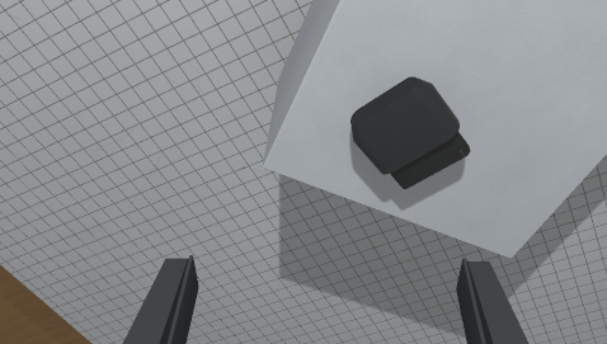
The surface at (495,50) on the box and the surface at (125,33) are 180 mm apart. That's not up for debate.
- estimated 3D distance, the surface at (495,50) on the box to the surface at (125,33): 180 mm
